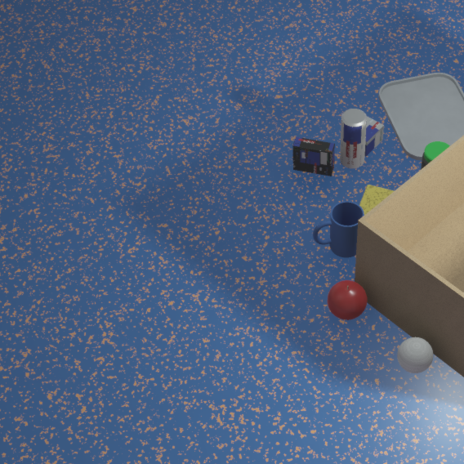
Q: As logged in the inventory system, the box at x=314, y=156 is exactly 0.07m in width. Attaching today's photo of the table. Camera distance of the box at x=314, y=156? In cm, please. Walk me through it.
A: True size = 7.0 cm (as stated)
Opposite edges: (292, 153), (333, 159)
Size in pixels = sqrt((333 - 292)**2 + (159 - 153)**2) = 41 px
Focal length ~ 1000 px
Distance from the camera = focal length * true size / size in pixels = 1000 * 7.0 / 41 = 170.7 cm
